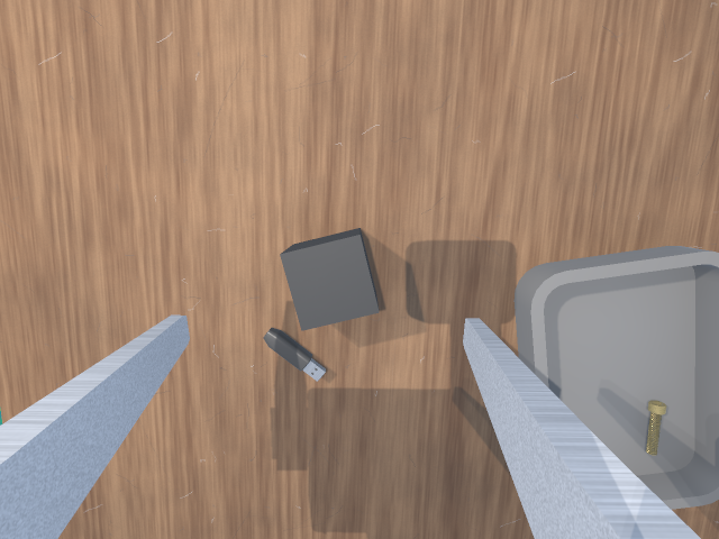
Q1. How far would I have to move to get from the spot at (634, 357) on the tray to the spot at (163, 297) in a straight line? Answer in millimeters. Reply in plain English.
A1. The distance is about 294 millimeters.

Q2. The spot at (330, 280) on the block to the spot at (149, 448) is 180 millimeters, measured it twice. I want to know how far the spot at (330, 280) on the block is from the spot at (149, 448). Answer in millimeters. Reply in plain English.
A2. 180 millimeters, going by the figure you gave.

